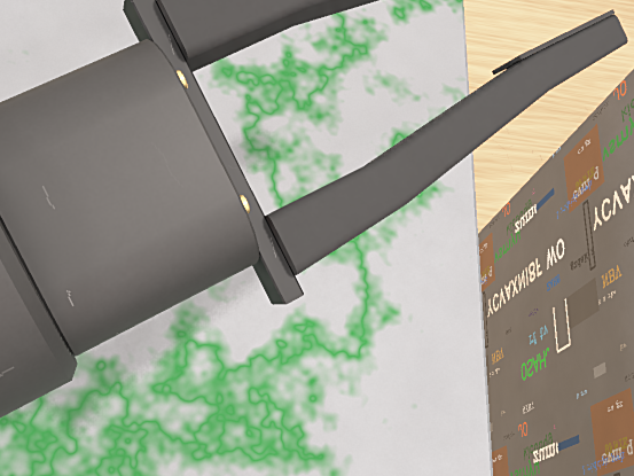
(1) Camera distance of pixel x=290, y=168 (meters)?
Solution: 0.433 m.
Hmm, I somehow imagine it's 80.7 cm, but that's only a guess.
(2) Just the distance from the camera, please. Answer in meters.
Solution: 0.433 m.
